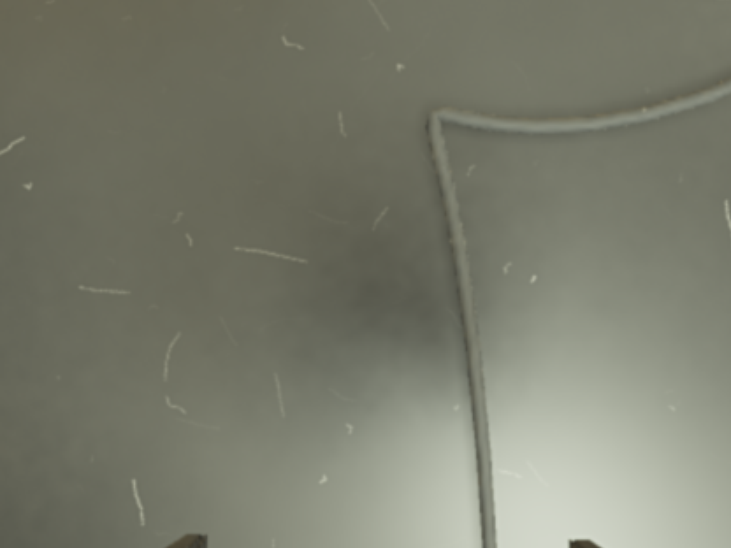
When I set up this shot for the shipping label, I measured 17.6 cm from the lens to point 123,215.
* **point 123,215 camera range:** 17.6 cm
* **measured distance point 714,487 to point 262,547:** 13.4 cm
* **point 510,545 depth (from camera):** 17.8 cm
